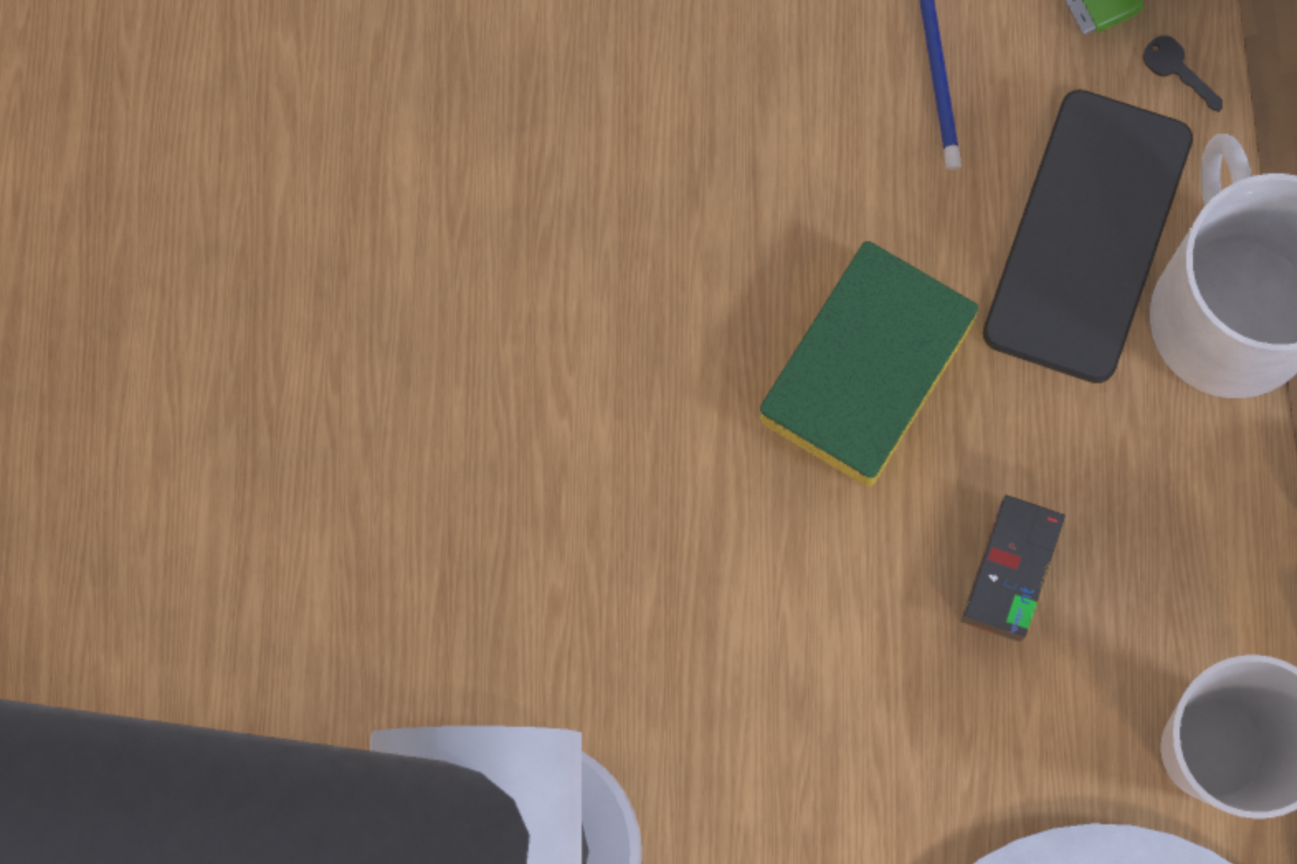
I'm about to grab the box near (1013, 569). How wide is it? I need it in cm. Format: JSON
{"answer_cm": 3.3}
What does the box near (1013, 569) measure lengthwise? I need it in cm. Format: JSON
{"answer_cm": 7}
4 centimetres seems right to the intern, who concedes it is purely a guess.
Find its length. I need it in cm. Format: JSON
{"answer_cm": 7}
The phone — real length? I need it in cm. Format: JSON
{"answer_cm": 15.1}
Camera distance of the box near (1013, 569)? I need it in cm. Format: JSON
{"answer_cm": 111.9}
